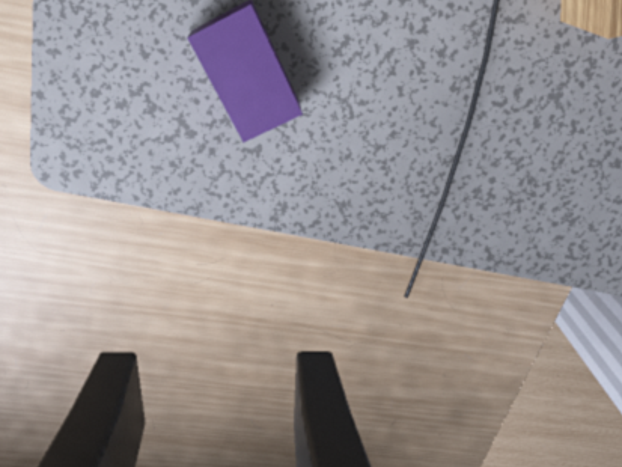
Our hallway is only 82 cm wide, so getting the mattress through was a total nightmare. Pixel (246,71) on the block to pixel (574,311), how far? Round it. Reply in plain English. As the crow flies, pixel (246,71) on the block to pixel (574,311) is 86 cm.
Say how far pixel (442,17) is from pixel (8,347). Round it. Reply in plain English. In the real scene, pixel (442,17) and pixel (8,347) are separated by 38 cm, point to point.
